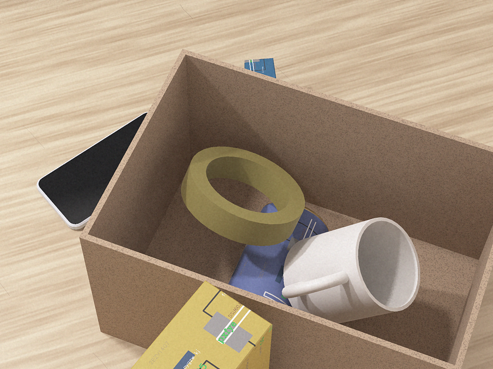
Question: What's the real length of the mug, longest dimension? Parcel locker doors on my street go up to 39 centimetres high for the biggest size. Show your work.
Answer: Distance from the camera ≈ 92.8 cm
Endpoints: (284, 286), (417, 258)
Apparent span = √((417 − 284)² + (286 − 258)²) = 136 px
Focal length ≈ 1100 px
Actual span = distance from the camera × apparent span ÷ focal length = 92.8 × 136 ÷ 1100 = 11.5 cm
